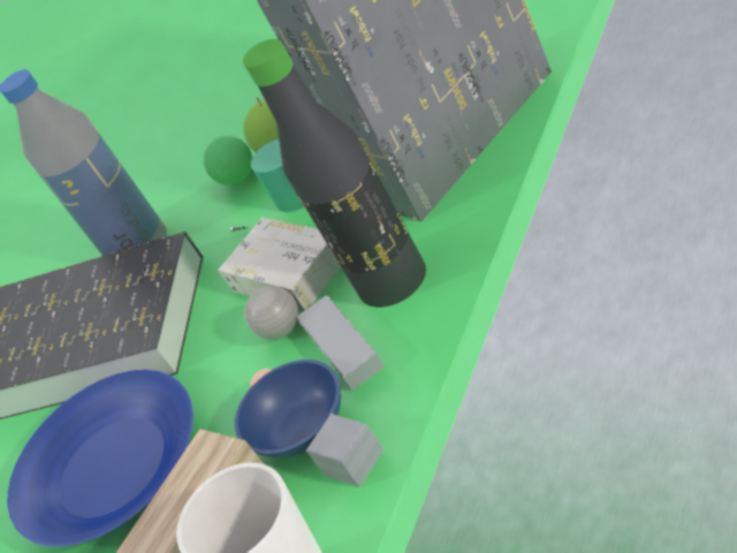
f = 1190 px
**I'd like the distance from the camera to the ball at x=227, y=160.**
The ball at x=227, y=160 sits 111.6 cm from the camera.

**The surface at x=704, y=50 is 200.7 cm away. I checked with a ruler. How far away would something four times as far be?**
That would be 802.8 cm.

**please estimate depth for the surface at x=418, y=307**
Measured from the camera, the surface at x=418, y=307 is 91.9 cm away.

